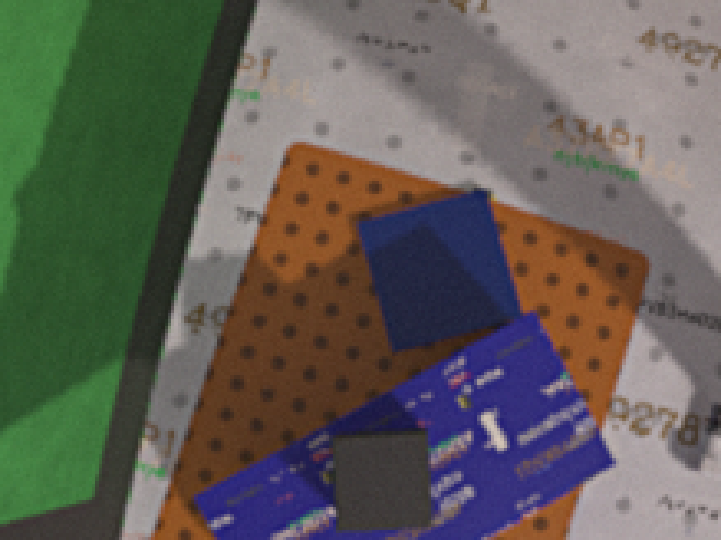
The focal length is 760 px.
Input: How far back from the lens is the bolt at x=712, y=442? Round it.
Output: 46 cm
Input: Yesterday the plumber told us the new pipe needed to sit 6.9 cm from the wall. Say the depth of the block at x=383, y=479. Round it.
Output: 36 cm
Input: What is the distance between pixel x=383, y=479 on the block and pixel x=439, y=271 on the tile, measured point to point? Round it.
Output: 18 cm
